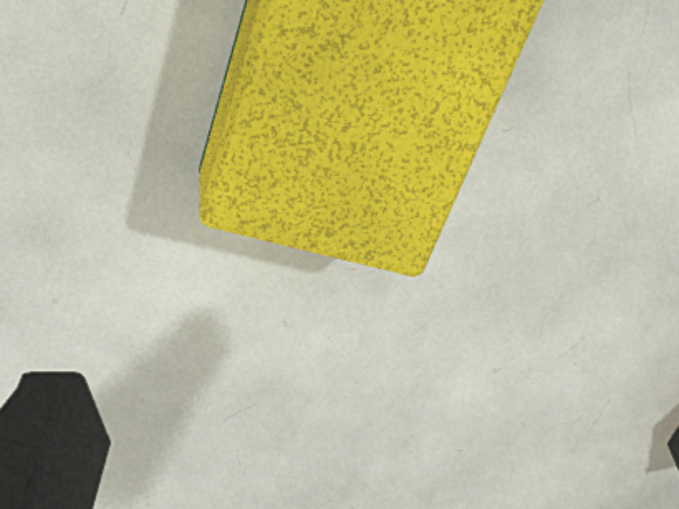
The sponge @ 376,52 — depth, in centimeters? Approx. 15.3 cm
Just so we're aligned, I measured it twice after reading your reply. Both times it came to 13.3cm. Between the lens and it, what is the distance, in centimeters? 13.3 cm
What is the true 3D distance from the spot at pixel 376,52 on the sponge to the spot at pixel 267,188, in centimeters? Approx. 3.6 cm
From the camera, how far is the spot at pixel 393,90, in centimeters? Approx. 13.7 cm
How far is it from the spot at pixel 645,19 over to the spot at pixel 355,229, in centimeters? Approx. 10 cm
